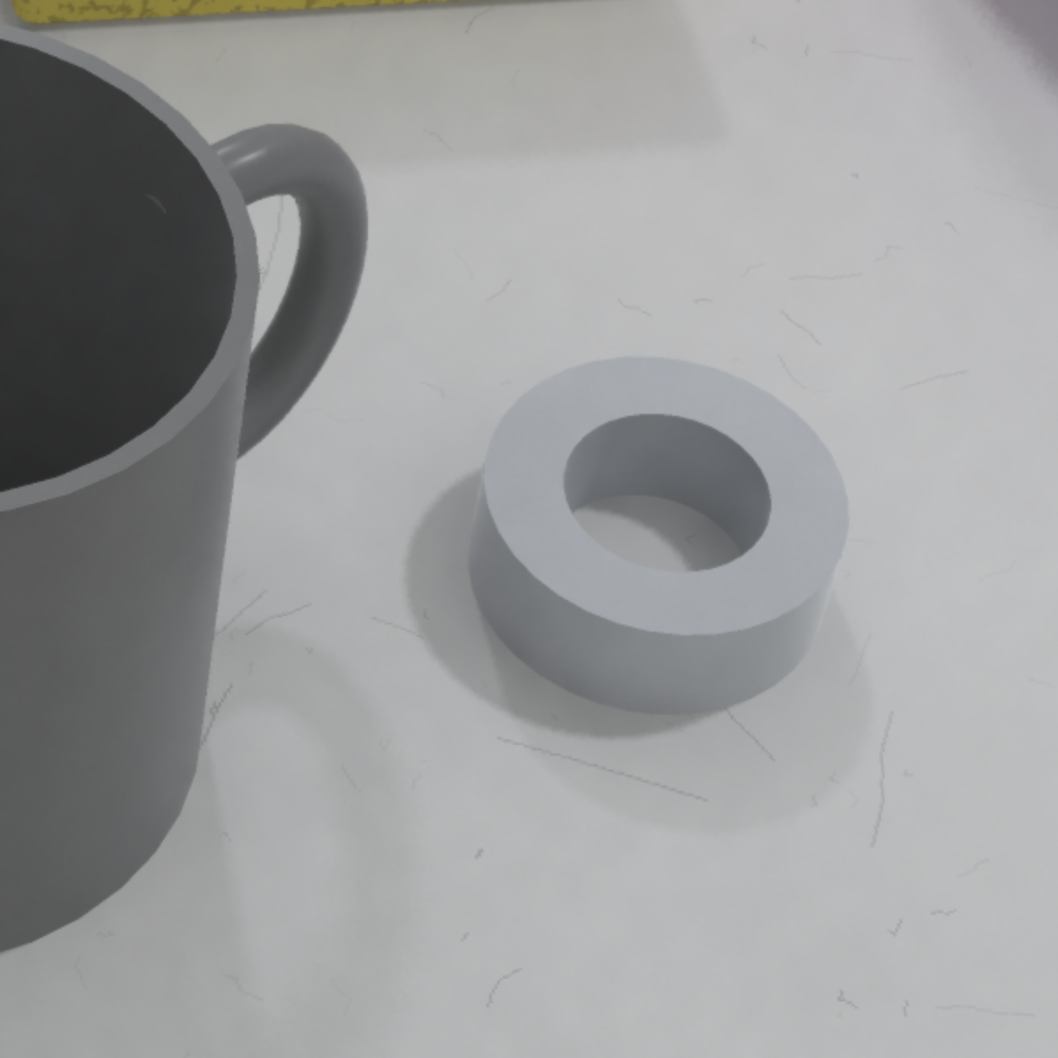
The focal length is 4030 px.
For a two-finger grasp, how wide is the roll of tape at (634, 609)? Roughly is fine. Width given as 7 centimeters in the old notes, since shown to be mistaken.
5 centimeters.

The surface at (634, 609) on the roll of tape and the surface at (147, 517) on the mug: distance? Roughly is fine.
11 centimeters.

